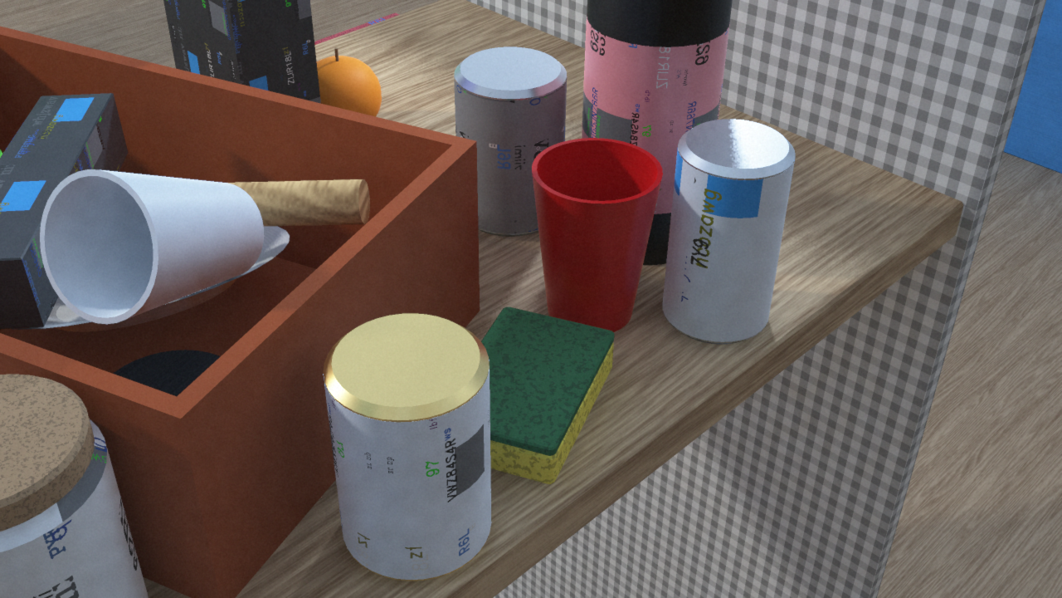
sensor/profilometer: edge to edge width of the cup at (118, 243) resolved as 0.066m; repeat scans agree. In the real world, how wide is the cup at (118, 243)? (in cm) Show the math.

Physical size = 6.6 cm (as stated)
Answer: 6.6 cm
